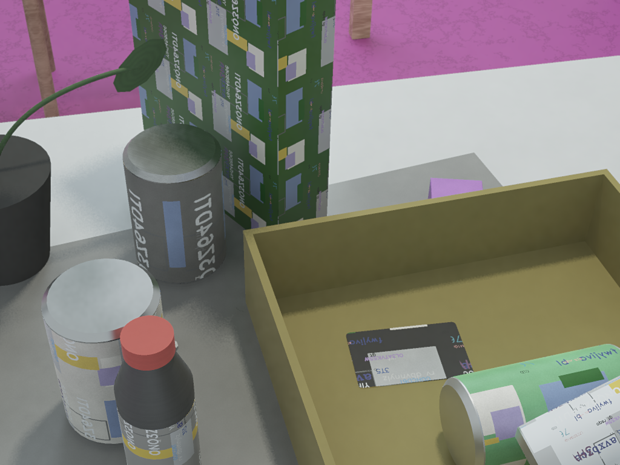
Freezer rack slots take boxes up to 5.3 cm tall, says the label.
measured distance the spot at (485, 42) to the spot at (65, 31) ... 105.7 cm.
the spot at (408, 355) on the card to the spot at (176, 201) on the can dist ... 20.6 cm.
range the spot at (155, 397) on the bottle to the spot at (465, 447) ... 20.2 cm.
